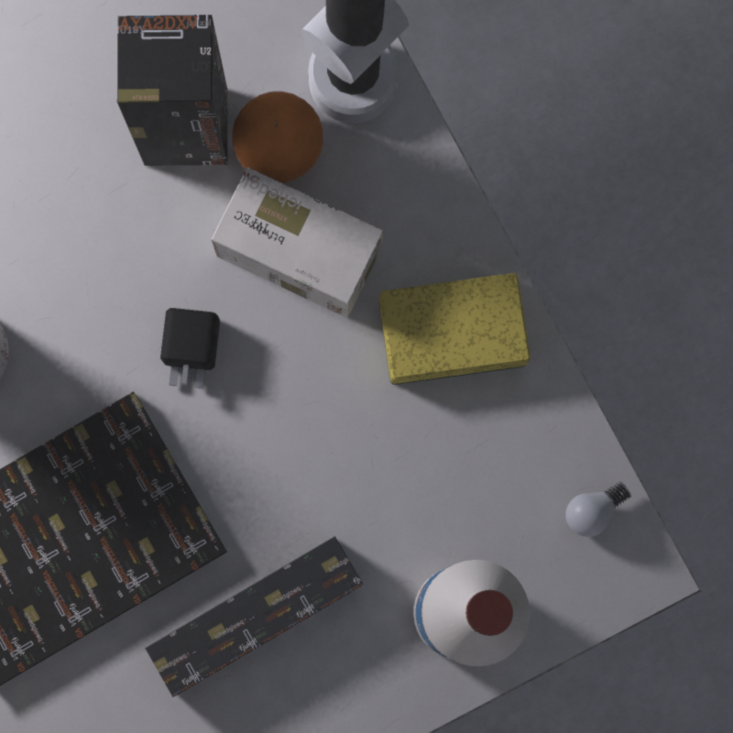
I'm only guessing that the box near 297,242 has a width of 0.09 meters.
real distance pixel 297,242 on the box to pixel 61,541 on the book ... 0.31 meters
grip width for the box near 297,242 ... 0.08 meters
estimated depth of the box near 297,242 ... 1.46 meters
